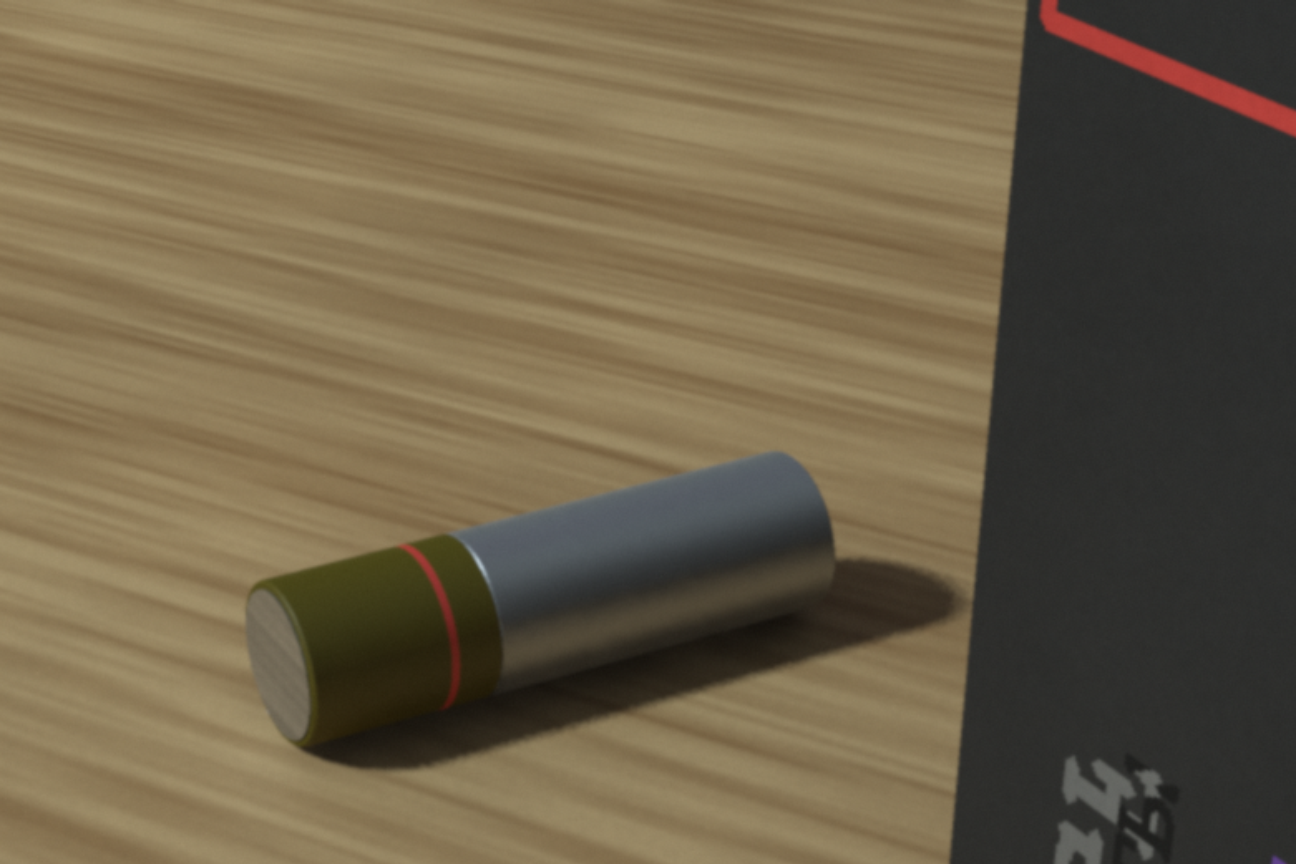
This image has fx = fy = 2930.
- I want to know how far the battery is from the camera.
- 9.5 in
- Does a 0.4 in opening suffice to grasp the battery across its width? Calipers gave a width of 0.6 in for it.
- No
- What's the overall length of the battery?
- 2.2 in
